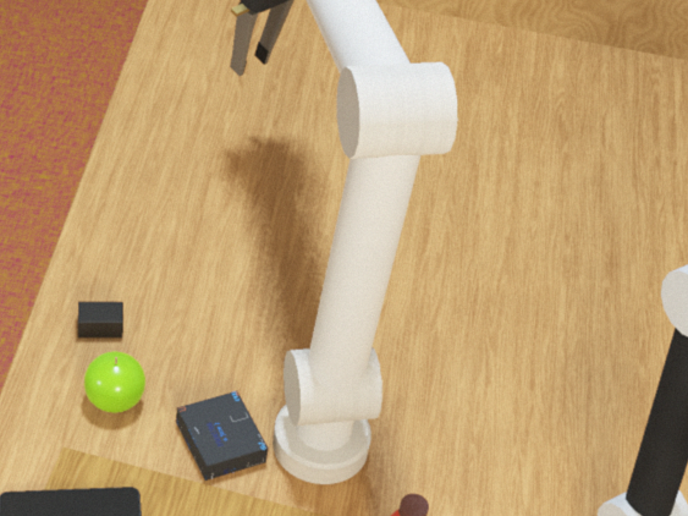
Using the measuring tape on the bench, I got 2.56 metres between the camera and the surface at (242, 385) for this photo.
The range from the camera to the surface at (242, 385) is 2.56 metres.
